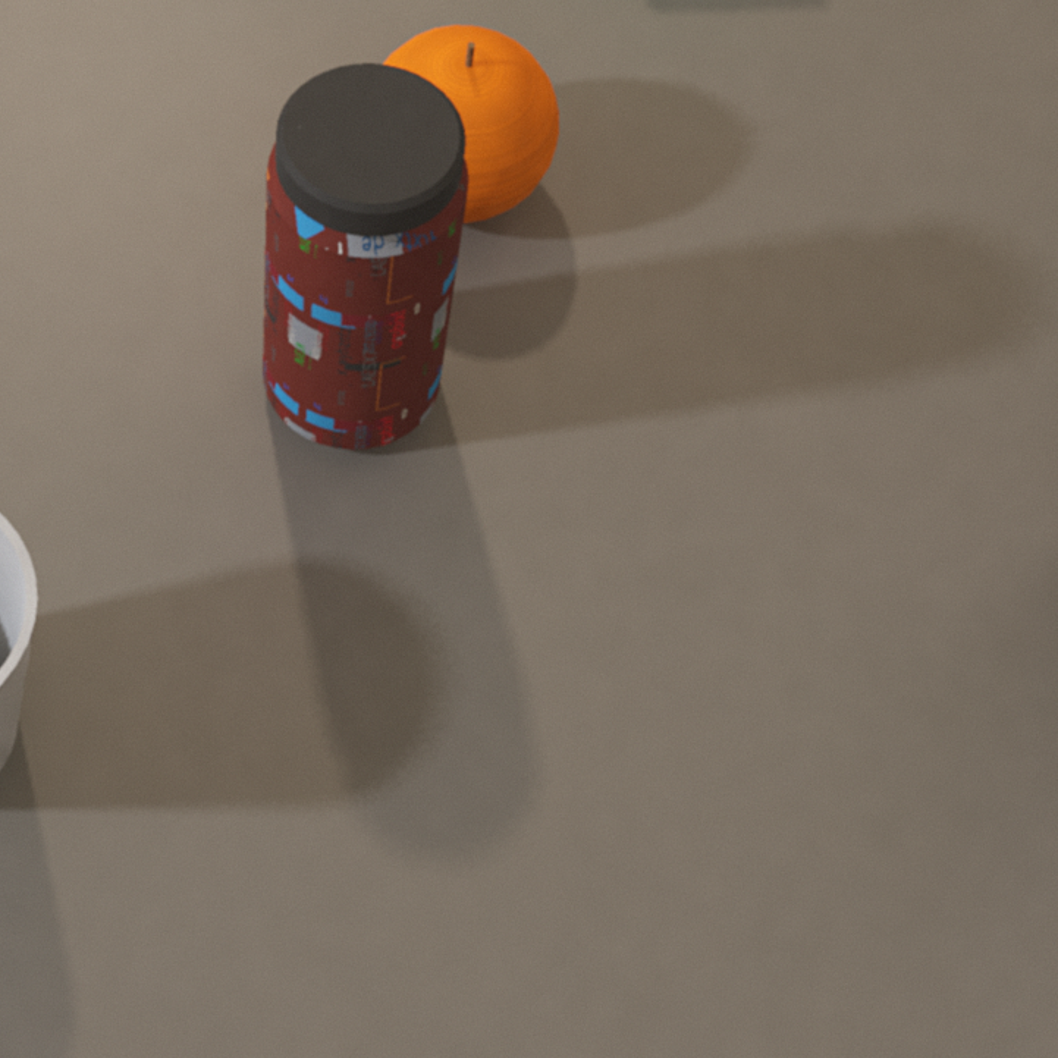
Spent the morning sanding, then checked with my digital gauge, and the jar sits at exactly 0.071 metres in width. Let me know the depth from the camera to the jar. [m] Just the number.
0.826
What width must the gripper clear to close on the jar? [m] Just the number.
0.071
